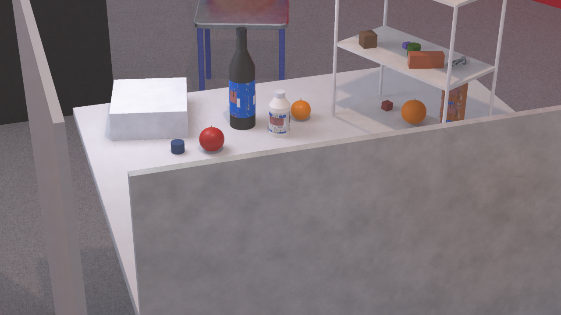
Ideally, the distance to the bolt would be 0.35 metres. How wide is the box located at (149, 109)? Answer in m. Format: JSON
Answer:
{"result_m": 0.22}
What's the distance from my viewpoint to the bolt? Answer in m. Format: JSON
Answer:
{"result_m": 2.58}
